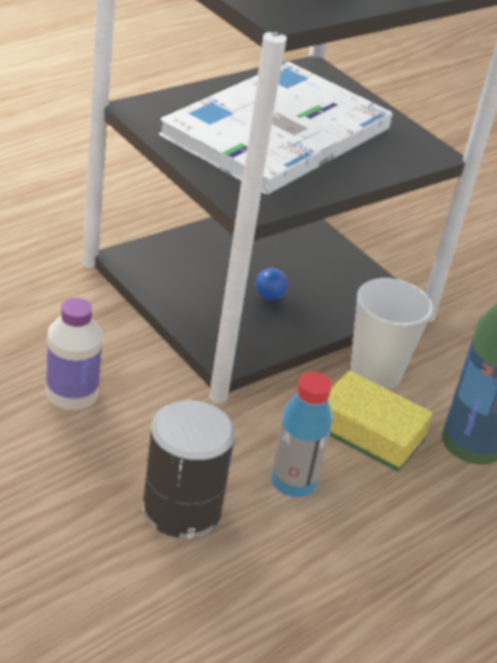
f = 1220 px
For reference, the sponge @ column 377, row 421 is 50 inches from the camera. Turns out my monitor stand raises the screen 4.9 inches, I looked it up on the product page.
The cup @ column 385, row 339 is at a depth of 51.7 inches.
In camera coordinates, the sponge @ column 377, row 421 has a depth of 50 inches.
